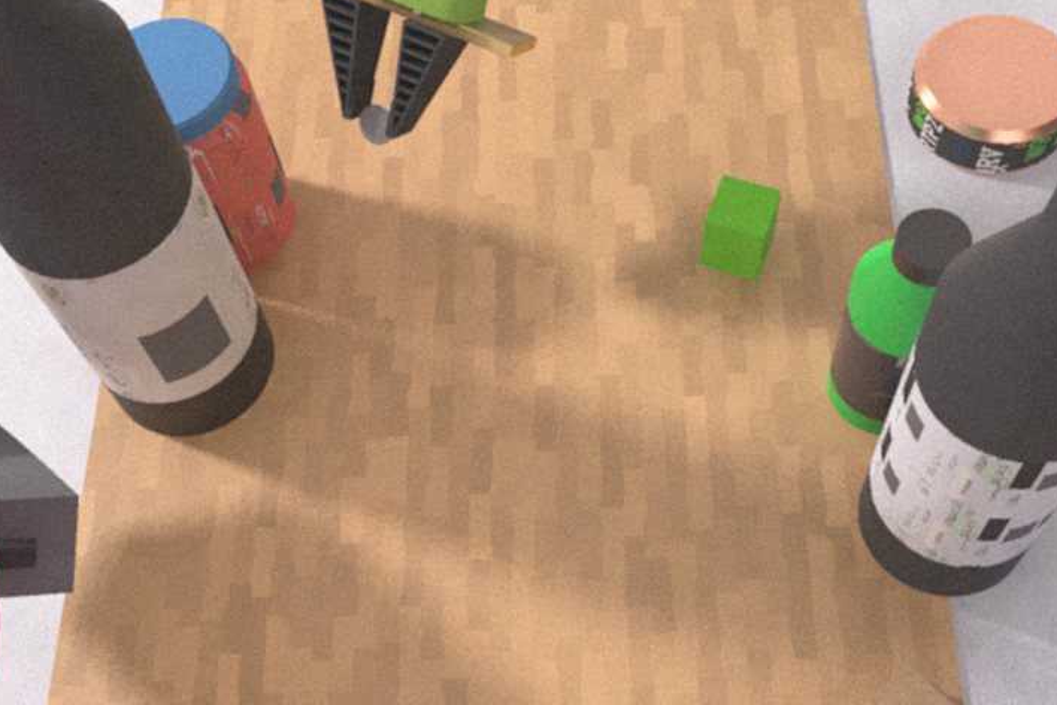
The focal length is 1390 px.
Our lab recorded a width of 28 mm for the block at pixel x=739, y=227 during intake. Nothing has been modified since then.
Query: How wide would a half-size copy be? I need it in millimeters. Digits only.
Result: 14
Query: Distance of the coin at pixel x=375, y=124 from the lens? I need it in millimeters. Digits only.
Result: 532
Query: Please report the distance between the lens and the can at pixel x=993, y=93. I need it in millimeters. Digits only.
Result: 573
